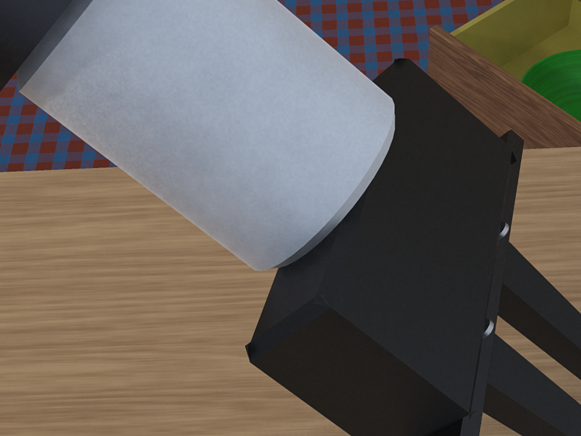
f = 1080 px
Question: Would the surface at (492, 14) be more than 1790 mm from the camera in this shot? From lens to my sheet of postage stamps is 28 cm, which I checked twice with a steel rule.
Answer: no

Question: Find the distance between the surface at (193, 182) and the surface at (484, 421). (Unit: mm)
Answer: 251

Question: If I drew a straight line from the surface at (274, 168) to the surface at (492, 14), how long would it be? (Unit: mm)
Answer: 1188

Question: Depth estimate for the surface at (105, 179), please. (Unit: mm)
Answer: 544

